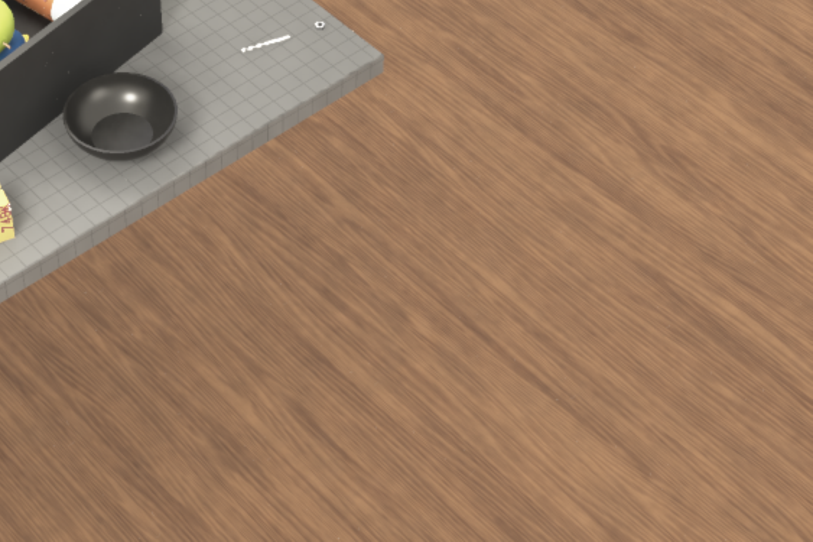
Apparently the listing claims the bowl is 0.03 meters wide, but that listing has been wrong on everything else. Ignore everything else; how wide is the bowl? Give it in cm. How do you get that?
Depth ~ 205.4 cm
Edge pixels: (62, 117), (175, 117)
Span in pixels = 175 - 62 = 113 px
Focal length ~ 1940 px
Actual span = depth * span in pixels / focal length = 205.4 * 113 / 1940 = 12.0 cm
